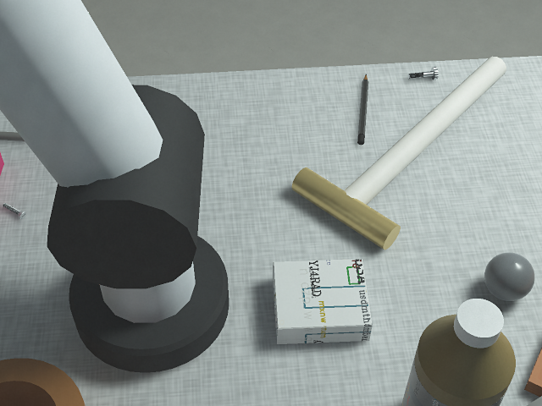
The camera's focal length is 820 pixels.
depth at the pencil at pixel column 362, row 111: 880 mm
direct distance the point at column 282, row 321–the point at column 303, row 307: 23 mm
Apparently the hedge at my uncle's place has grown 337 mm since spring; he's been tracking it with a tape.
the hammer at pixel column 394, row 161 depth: 808 mm
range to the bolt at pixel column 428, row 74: 917 mm
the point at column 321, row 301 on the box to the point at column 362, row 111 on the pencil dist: 262 mm
